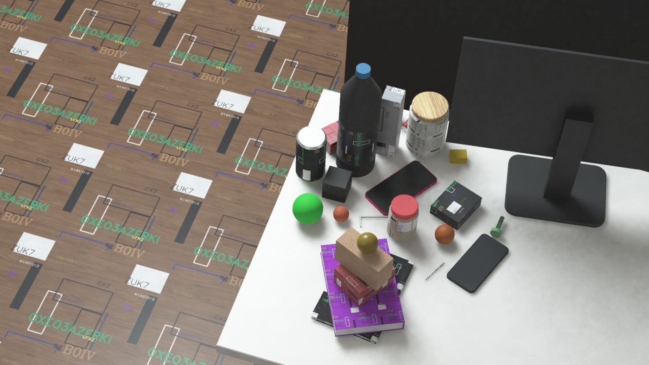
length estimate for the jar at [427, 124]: 15 cm
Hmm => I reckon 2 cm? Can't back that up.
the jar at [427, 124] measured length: 15 cm
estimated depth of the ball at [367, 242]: 245 cm
